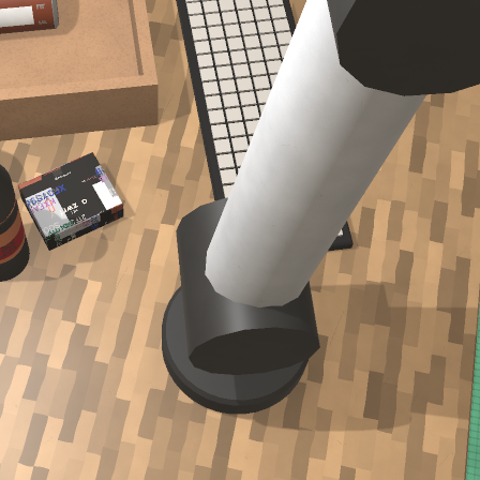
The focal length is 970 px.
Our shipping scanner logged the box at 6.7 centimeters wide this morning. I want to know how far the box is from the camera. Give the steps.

Physical span ≈ 6.7 cm, as given
Edges: (32, 218), (110, 182)
Span in the image = √((110 − 32)² + (218 − 182)²) = 86 px
Depth = focal length × physical span ÷ span in the image = 970 × 6.7 ÷ 86 = 75.6 cm
